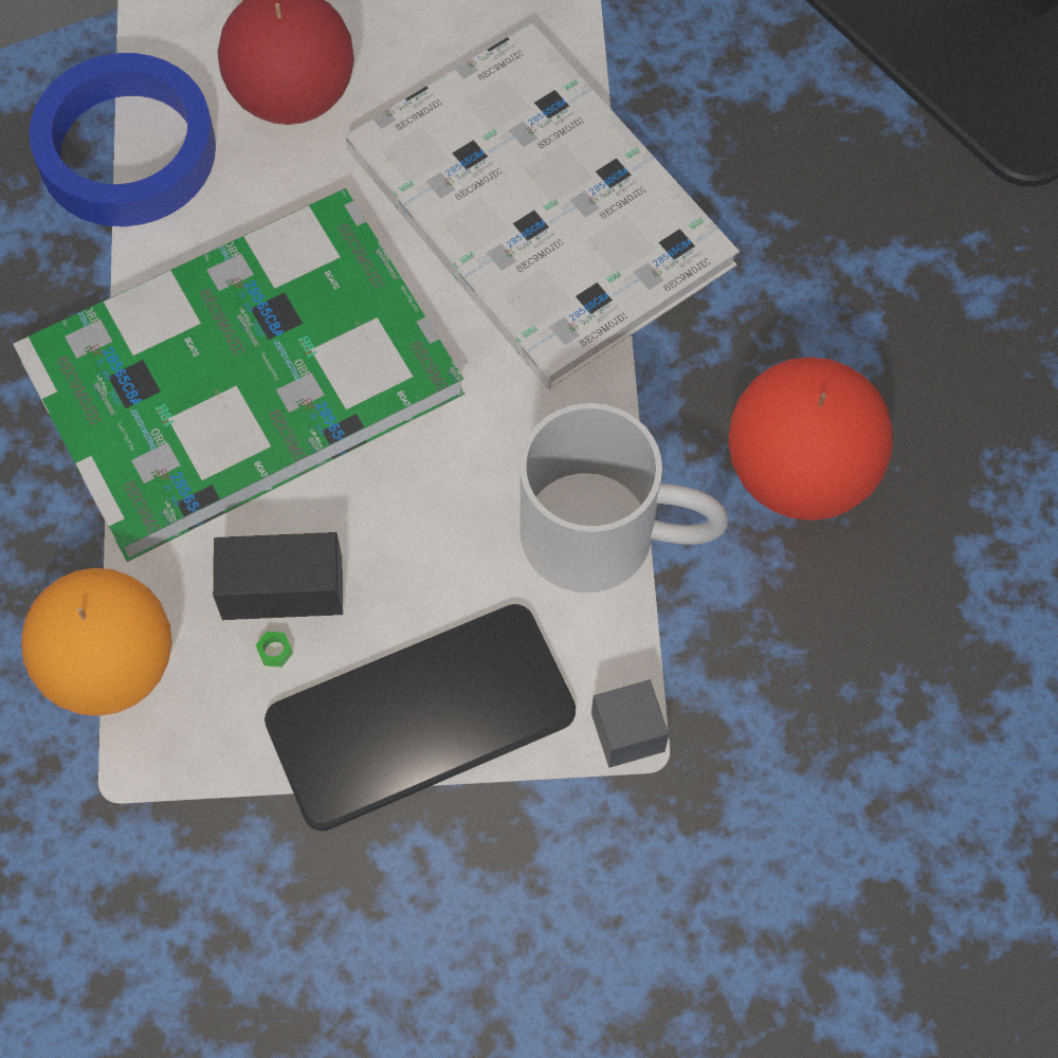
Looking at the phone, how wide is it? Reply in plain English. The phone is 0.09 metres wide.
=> 0.09 metres wide.
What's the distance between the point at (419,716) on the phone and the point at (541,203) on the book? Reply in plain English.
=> 0.38 metres
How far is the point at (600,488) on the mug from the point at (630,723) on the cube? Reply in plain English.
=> It comes to 0.18 metres.
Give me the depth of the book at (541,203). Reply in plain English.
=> It's 1.42 metres away.
